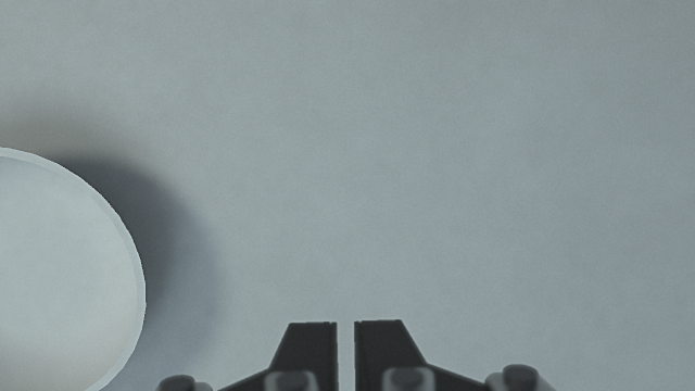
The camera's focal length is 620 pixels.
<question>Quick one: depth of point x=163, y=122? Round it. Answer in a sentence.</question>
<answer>Seen from the camera, point x=163, y=122 lies at a depth of 9 inches.</answer>
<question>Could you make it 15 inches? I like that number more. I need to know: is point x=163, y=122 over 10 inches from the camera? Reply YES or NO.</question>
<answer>NO.</answer>
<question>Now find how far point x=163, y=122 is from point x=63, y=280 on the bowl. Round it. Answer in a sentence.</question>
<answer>As the crow flies, point x=63, y=280 on the bowl to point x=163, y=122 is 3 inches.</answer>
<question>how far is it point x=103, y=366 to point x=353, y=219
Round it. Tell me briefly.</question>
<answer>Straight-line distance, point x=103, y=366 to point x=353, y=219: 4 inches.</answer>
